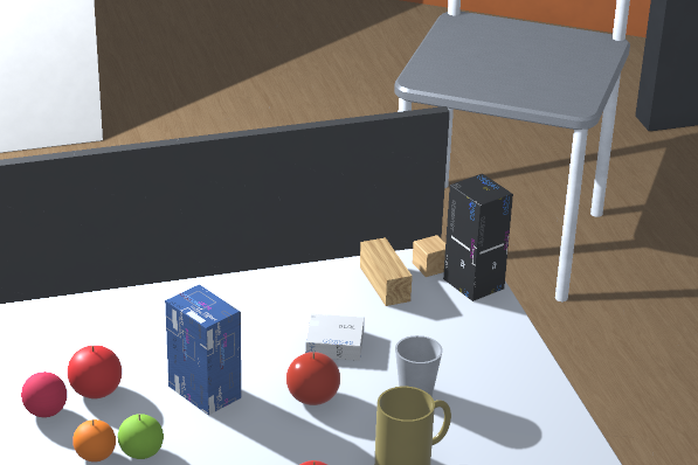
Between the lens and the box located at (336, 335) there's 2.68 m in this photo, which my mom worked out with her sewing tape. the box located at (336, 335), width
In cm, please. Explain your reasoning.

Depth ≈ 268.0 cm (given)
Edge pixels: (307, 334), (362, 339)
Apparent span = sqrt((362 - 307)^2 + (339 - 334)^2) = 55 px
Focal length ≈ 1760 px
Physical span = depth * apparent span / focal length = 268.0 * 55 / 1760 = 8.4 cm
